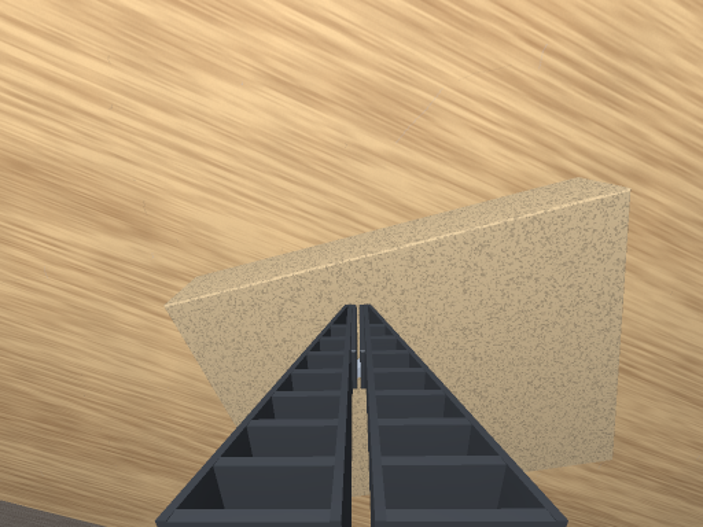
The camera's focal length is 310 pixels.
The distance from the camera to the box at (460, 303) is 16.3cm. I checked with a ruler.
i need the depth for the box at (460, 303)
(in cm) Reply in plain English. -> 16.3 cm, going by the figure you gave.
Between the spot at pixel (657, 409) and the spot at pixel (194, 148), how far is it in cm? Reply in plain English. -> 37.6 cm
